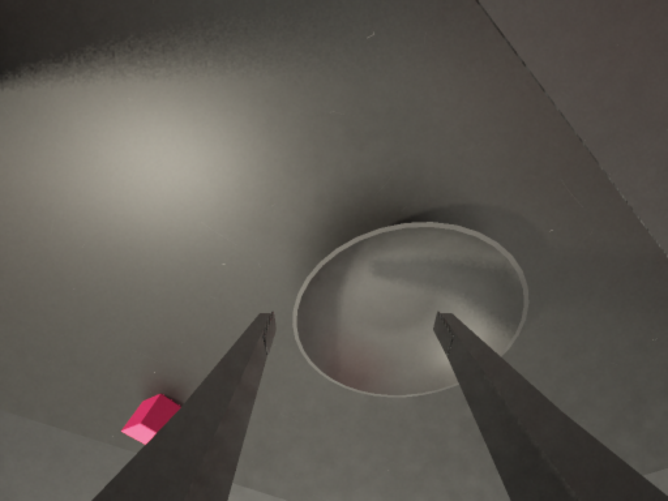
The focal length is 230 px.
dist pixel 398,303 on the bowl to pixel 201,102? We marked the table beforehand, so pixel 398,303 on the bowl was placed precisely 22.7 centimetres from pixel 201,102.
22.7 centimetres
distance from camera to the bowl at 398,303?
~22.4 centimetres
